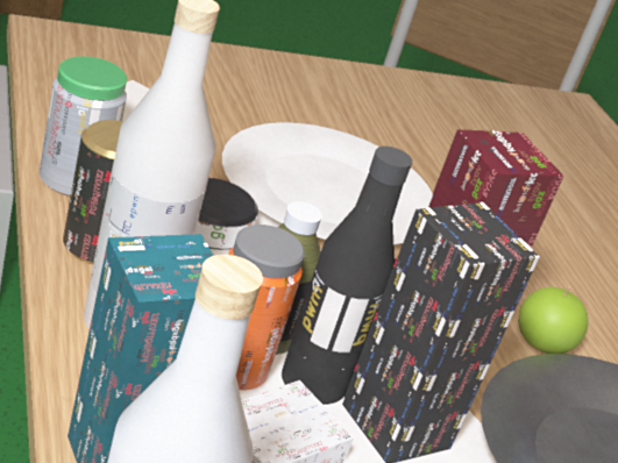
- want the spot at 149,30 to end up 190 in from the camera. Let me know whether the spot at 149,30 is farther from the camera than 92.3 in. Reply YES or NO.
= YES
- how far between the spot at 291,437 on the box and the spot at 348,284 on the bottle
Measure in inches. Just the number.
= 5
